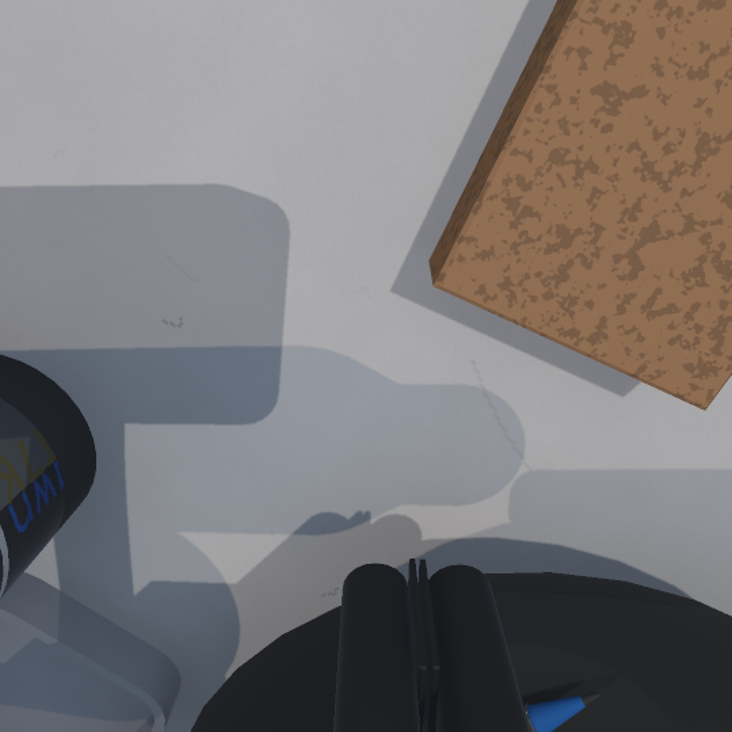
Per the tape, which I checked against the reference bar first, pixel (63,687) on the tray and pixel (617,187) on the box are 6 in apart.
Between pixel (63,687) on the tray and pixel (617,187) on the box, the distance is 6 in.
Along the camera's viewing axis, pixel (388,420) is 4 in out.
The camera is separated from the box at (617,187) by 3 in.
